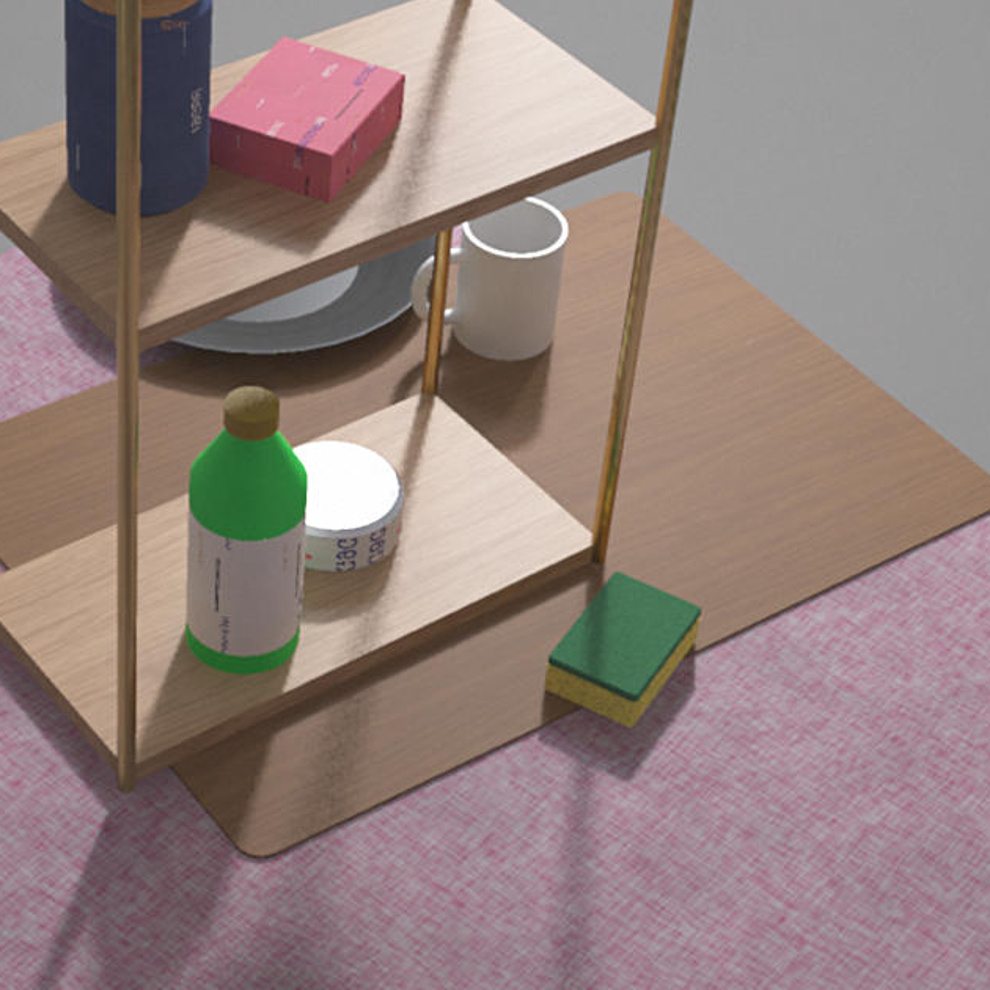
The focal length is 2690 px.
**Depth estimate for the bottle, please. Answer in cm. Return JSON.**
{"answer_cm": 145}

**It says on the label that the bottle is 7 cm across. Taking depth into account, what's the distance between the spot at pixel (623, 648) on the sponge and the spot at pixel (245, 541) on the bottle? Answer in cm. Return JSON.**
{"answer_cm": 26}

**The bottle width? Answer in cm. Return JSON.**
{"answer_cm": 7}

